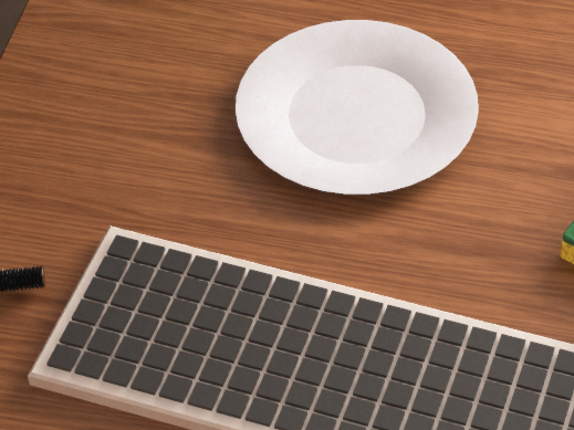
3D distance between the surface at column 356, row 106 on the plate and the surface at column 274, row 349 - 23.1cm.
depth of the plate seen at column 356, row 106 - 127.5cm.
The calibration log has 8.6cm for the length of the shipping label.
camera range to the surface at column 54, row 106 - 128.9cm.
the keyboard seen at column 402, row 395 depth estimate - 109.4cm.
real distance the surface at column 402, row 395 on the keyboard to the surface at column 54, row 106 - 36.3cm.
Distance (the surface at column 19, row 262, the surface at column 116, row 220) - 7.2cm.
